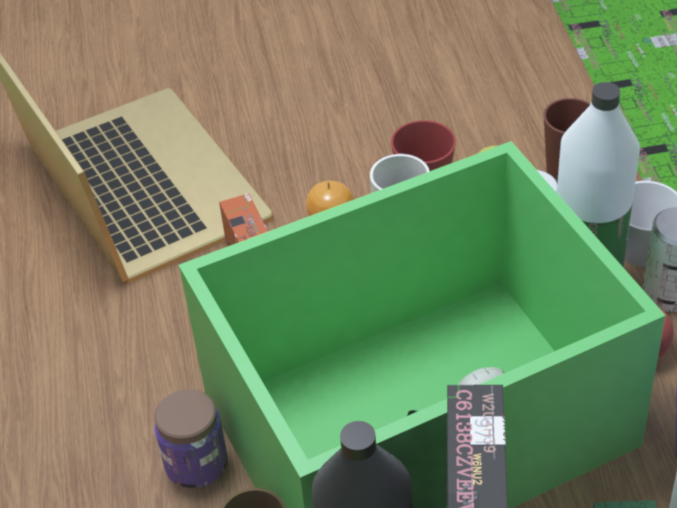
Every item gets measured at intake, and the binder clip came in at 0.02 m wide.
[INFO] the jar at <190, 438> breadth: 0.07 m
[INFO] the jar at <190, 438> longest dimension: 0.11 m
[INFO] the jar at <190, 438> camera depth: 1.4 m
